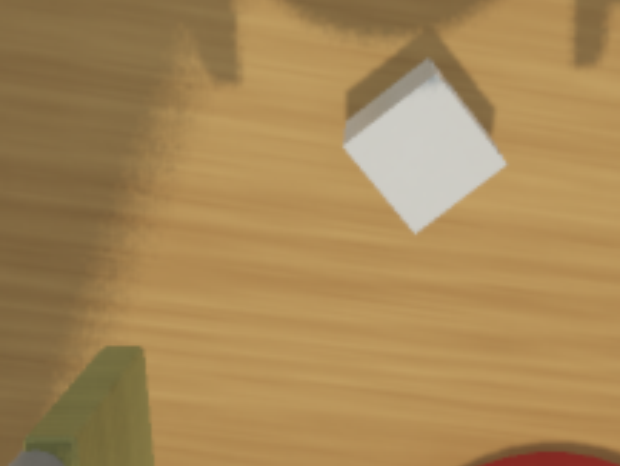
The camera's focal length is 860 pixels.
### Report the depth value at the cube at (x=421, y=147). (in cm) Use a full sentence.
The distance between the lens and the cube at (x=421, y=147) is 21.8cm.

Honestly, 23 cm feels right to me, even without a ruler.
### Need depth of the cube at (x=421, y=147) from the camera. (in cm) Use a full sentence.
The camera depth at the cube at (x=421, y=147) is 21.8cm.

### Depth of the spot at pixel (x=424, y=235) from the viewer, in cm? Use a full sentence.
The distance between the lens and the spot at pixel (x=424, y=235) is 25.8cm.

